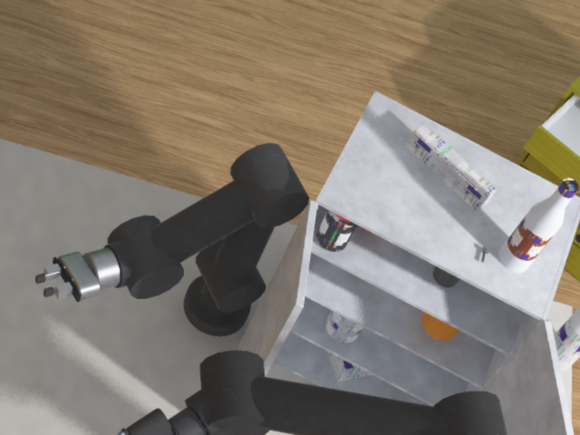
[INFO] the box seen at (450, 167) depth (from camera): 2.21 metres.
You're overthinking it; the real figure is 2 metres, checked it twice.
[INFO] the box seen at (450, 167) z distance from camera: 2 metres.
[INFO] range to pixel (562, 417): 1.82 metres.
